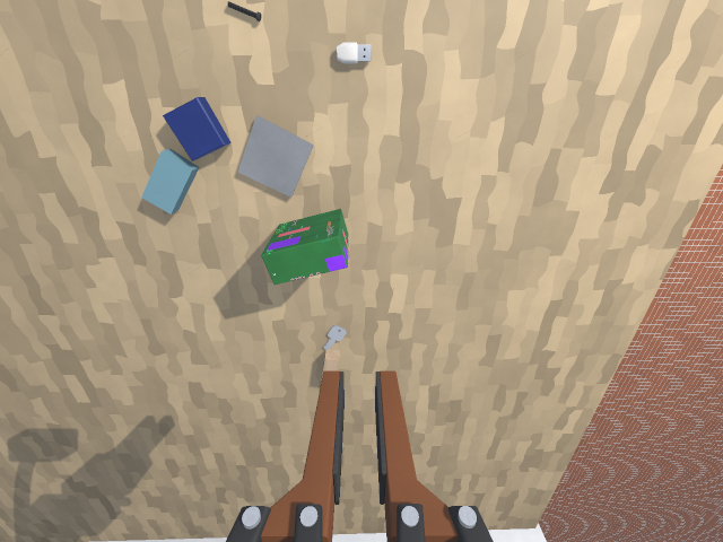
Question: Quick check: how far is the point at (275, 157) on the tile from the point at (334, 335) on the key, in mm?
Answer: 233 mm

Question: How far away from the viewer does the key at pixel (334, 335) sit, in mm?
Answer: 426 mm

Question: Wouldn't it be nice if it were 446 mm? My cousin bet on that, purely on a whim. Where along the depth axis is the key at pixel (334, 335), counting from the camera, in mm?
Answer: 426 mm

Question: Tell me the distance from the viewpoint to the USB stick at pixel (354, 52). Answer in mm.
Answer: 275 mm

